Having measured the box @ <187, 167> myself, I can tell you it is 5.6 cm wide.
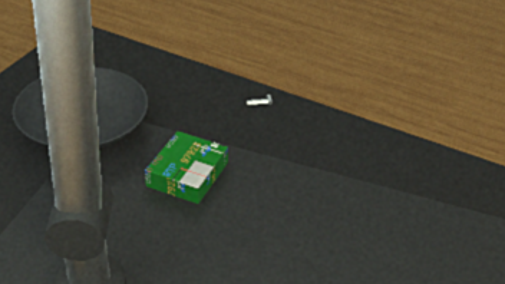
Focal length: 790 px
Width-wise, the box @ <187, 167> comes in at 5.6 cm.
